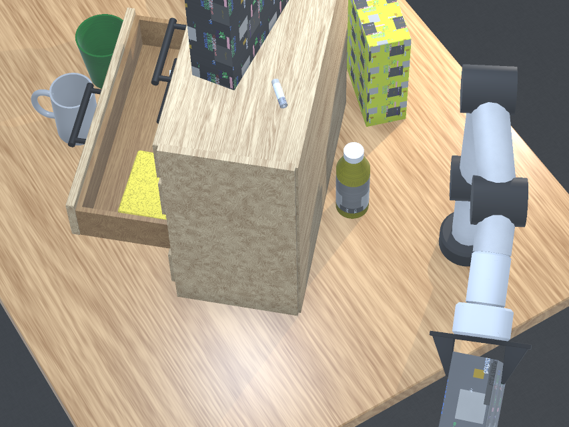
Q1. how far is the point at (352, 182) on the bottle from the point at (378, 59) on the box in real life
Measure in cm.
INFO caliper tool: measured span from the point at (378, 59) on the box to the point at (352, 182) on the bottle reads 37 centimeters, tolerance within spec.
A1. The straight-line distance between the point at (378, 59) on the box and the point at (352, 182) on the bottle is 37 centimeters.

